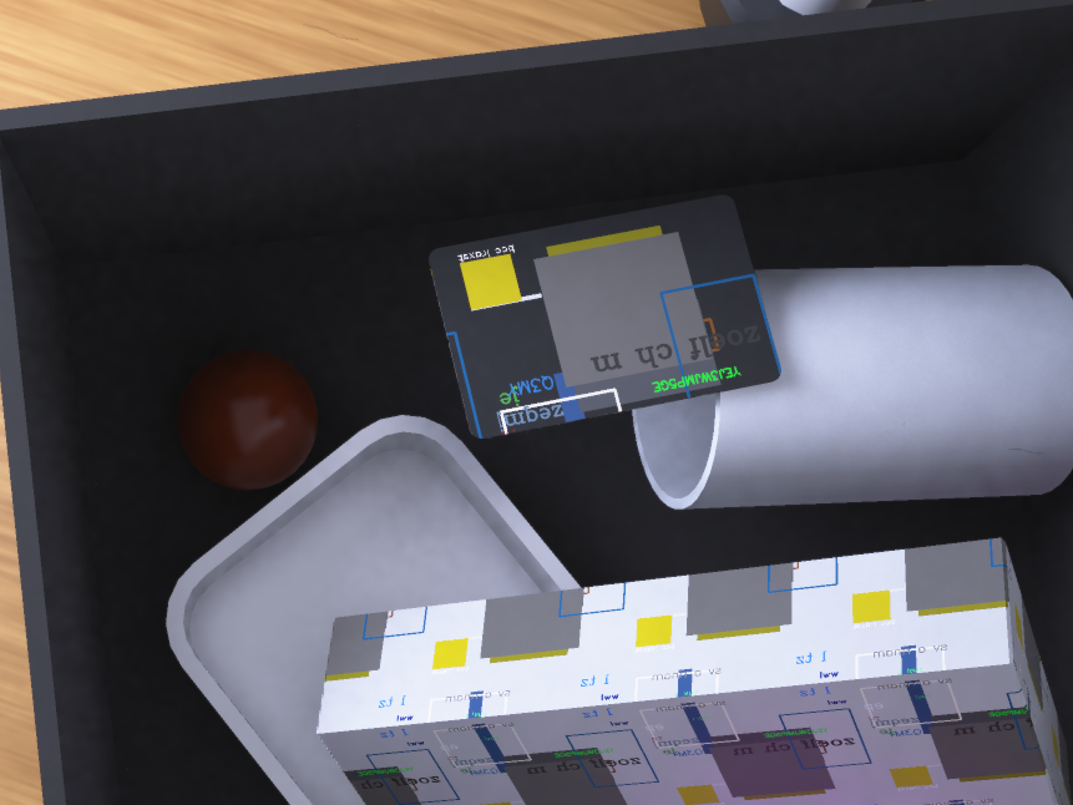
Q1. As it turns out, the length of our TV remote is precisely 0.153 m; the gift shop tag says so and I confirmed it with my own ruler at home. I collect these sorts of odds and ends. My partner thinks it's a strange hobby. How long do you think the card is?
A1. 0.086 m

